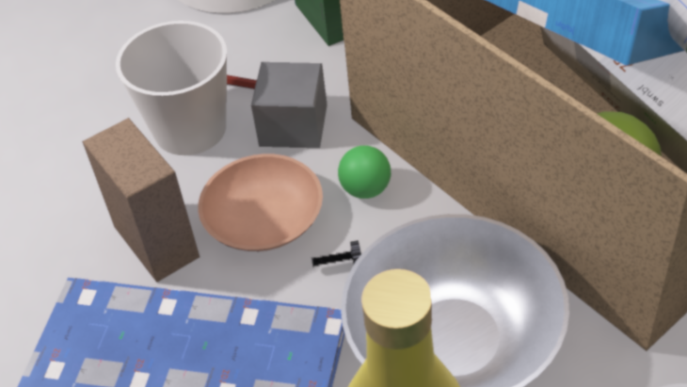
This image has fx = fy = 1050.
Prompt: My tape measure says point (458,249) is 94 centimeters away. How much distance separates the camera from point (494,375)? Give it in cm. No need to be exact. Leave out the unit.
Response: 88

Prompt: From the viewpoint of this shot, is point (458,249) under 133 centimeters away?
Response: Yes.

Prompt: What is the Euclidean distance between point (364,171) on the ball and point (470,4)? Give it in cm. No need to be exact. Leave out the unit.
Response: 25

